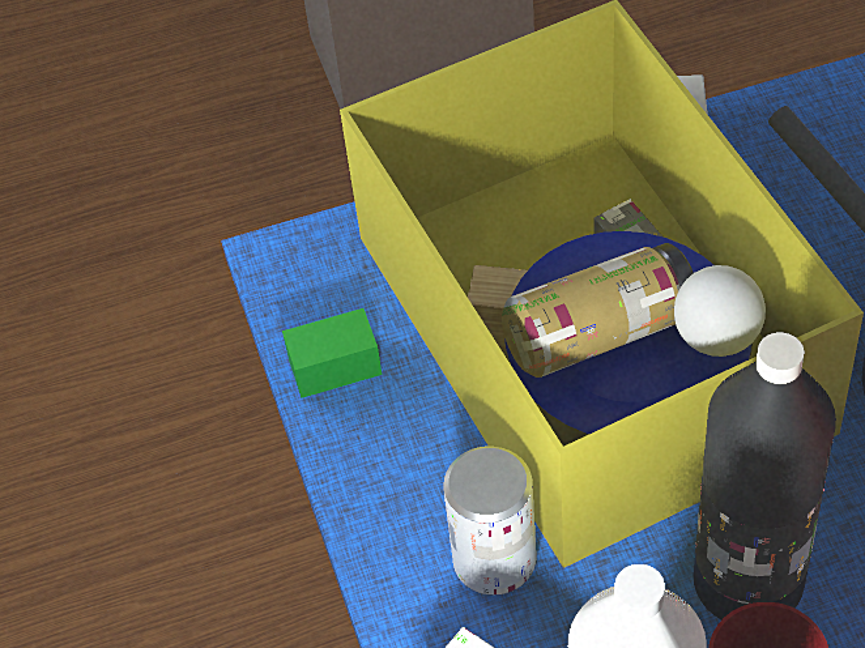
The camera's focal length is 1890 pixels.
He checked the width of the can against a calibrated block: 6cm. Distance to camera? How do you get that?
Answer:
True span ≈ 6.0 cm (from the question)
Edges: (448, 525), (533, 516)
Span in the image = sqrt((533 - 448)^2 + (525 - 516)^2) = 85 px
Distance from the camera = focal length * true span / span in the image = 1890 * 6.0 / 85 = 133.4 cm
